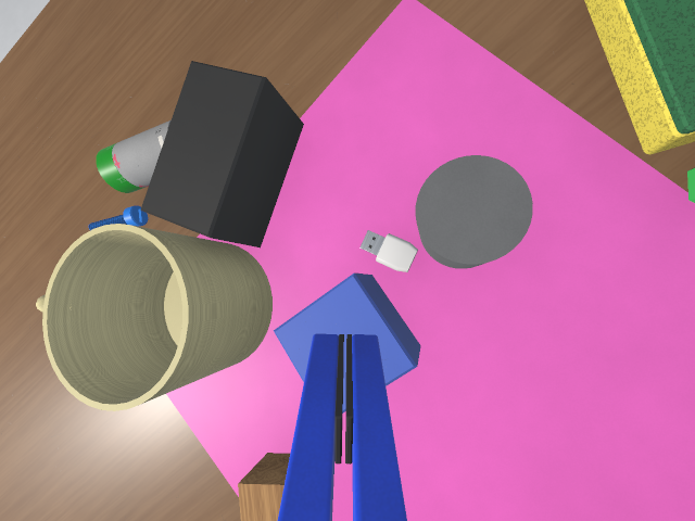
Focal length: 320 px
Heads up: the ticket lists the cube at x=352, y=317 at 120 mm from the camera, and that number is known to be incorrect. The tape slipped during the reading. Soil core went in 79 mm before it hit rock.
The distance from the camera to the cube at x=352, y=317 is 148 mm.
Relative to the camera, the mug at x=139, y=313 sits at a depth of 211 mm.
